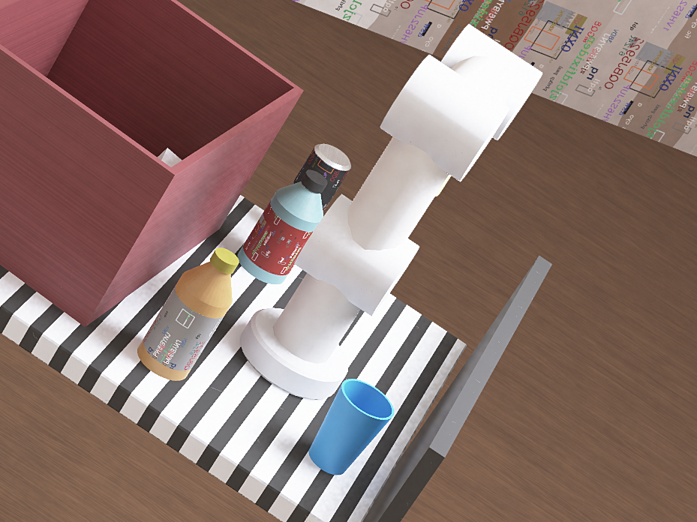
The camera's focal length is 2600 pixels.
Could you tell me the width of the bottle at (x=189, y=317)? 0.06 meters
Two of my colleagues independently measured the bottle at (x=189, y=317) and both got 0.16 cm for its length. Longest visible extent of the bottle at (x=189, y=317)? I think there's been a mix-up: it looks like 0.16 meters, not 0.16 cm.
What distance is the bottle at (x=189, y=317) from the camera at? 2.88 meters
